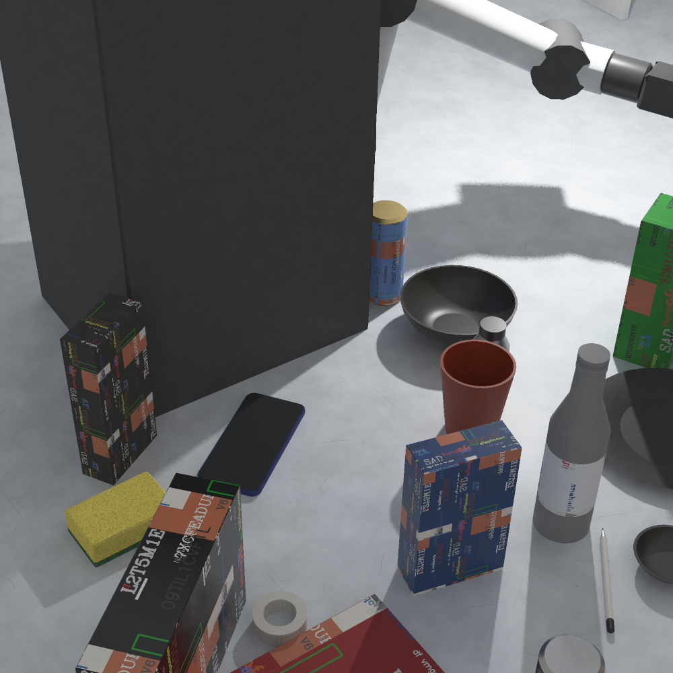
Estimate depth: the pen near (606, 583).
About 116.2 cm
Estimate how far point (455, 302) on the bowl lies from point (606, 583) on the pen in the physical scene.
About 47.7 cm
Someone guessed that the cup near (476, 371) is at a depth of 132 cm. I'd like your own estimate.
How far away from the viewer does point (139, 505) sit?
About 120.1 cm
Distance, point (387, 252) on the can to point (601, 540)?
About 46.3 cm
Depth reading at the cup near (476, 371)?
About 133.7 cm
